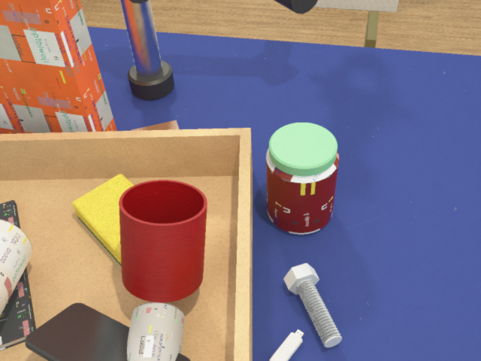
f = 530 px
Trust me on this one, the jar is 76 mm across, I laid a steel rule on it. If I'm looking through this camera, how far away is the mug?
484 mm.
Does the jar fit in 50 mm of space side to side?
No.
